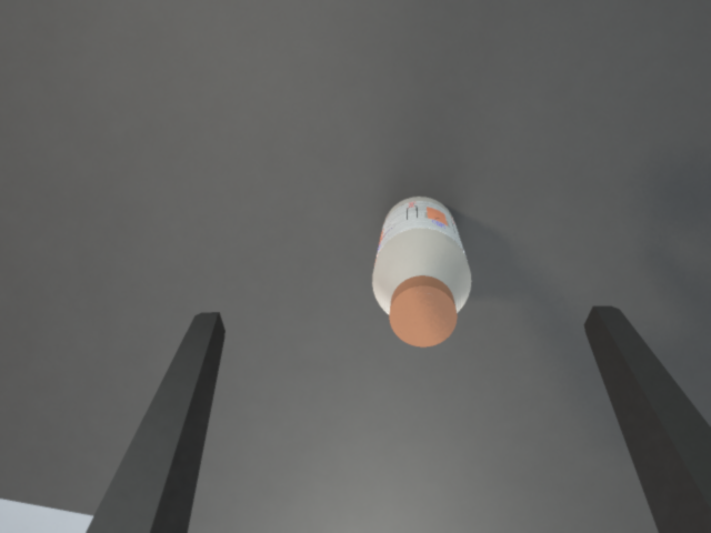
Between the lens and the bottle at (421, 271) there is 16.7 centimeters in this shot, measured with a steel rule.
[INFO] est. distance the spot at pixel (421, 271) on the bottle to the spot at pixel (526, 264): 10.7 centimeters
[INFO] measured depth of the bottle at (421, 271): 16.7 centimeters
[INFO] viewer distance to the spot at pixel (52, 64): 24.4 centimeters
